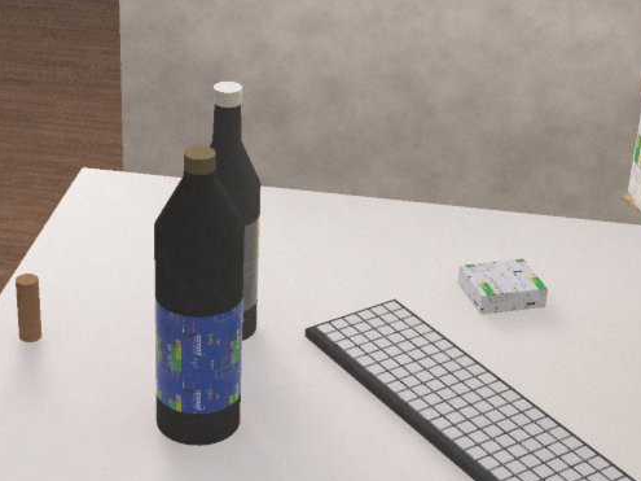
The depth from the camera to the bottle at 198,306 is 4.5 feet.
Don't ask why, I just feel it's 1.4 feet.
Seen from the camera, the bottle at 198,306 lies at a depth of 4.5 feet.
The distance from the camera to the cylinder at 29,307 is 5.2 feet.
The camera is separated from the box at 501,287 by 5.6 feet.
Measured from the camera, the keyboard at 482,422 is 4.9 feet away.
